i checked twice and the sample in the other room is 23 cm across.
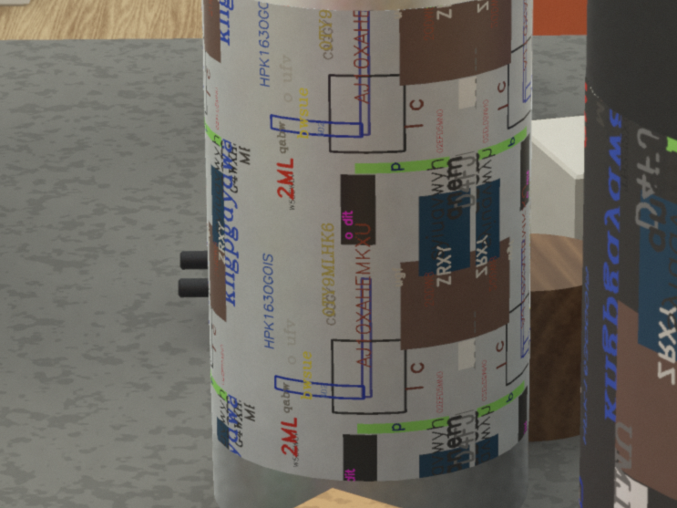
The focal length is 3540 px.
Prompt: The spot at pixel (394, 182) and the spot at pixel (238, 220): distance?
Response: I get 3.4 cm.

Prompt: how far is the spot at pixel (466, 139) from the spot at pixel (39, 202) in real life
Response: The distance is about 25.1 cm.

